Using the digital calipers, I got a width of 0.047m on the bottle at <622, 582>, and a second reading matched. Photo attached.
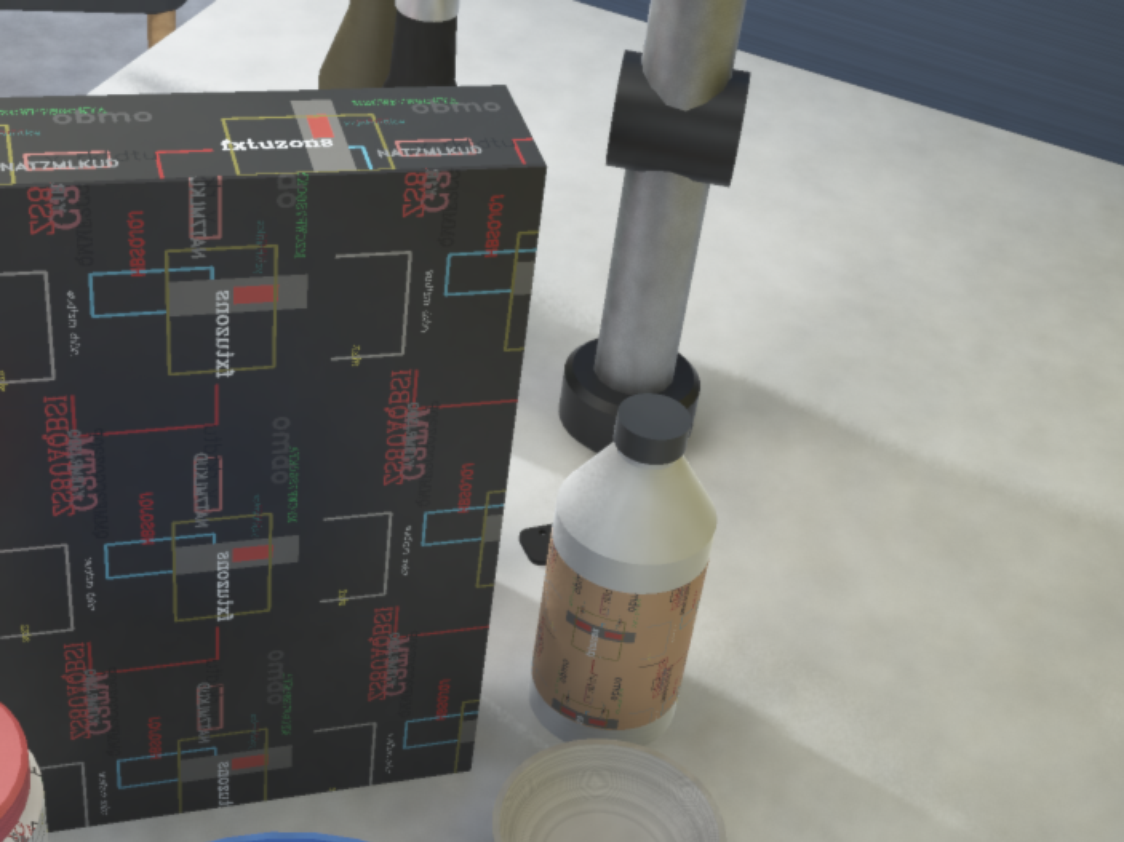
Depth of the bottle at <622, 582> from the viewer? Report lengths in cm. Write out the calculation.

Physical size = 4.7 cm (given)
Endpoints: (547, 557), (702, 582)
Size in the image = sqrt((702 - 547)^2 + (582 - 557)^2) = 157 px
Focal length ≈ 1860 px
Depth = focal length * physical size / size in the image = 1860 * 4.7 / 157 = 55.7 cm
